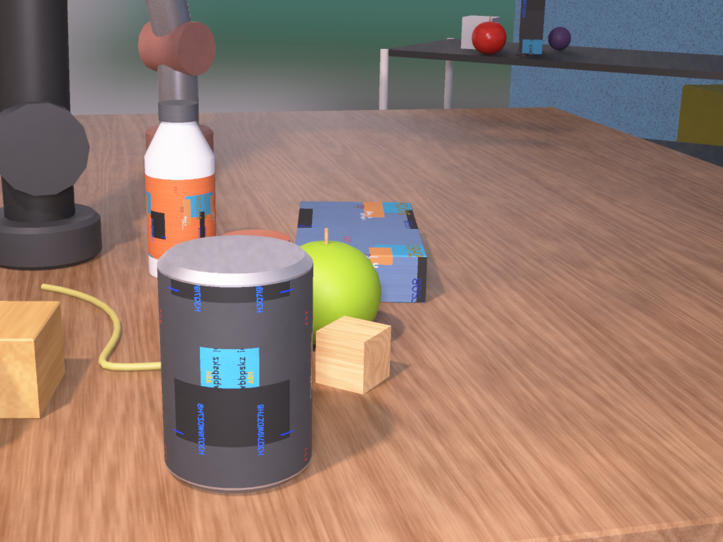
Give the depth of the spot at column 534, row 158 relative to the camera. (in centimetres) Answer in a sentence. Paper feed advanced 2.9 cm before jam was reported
Measured from the camera, the spot at column 534, row 158 is 133 cm away.
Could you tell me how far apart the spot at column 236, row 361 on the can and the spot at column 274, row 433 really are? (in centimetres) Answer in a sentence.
The segment joining the spot at column 236, row 361 on the can and the spot at column 274, row 433 has a length of 4.2 cm.
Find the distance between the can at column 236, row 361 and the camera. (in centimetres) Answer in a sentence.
The depth of the can at column 236, row 361 is 47.8 cm.
